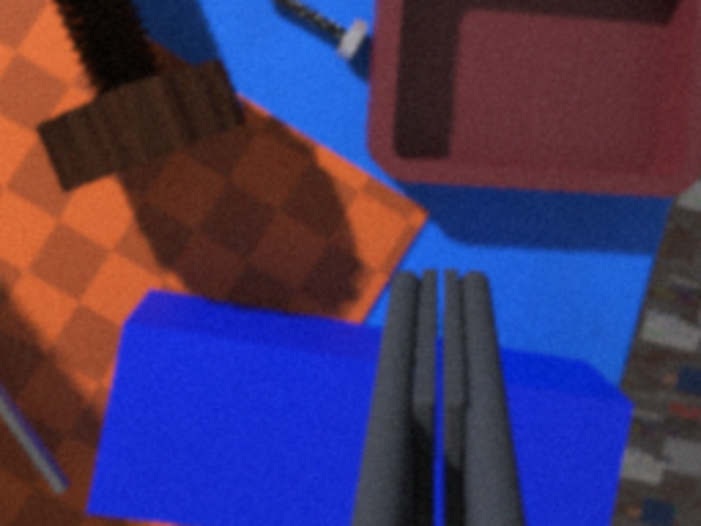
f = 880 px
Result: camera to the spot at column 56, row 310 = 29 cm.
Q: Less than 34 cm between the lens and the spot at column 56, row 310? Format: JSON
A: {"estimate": true}
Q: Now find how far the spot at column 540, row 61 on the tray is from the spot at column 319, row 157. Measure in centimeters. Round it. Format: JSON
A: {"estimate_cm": 8}
